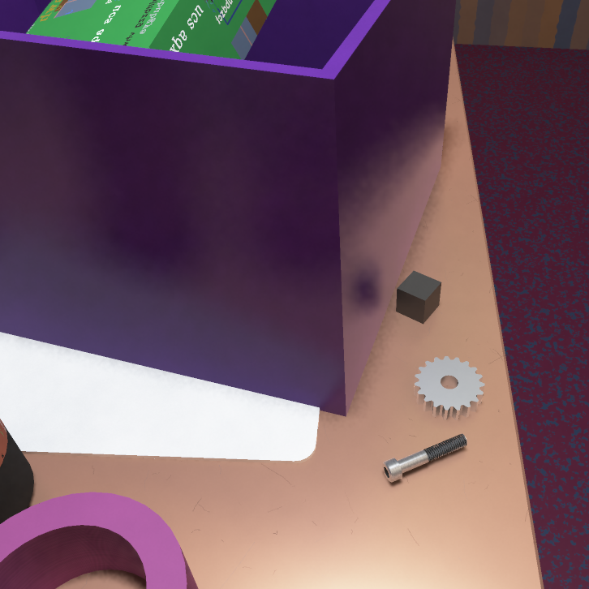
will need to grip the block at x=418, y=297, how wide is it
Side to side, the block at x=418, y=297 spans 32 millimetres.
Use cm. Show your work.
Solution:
True span = 3.2 cm (as stated)
So the width is 3.2 cm.
